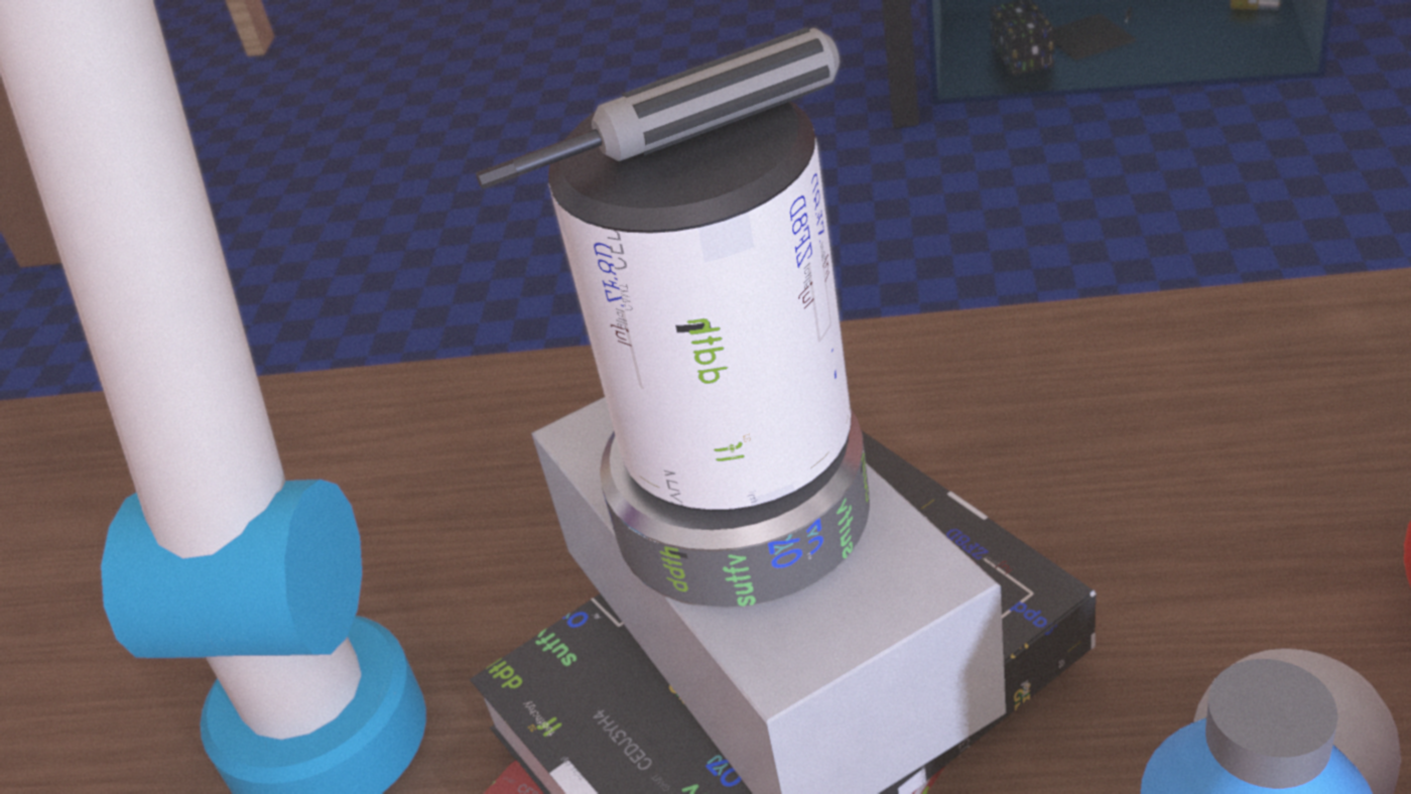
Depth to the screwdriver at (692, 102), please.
0.387 m.

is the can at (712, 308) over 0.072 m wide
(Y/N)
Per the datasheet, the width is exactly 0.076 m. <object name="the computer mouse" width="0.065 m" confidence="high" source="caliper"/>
Y.

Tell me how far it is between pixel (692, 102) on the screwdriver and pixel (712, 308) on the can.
0.059 m.

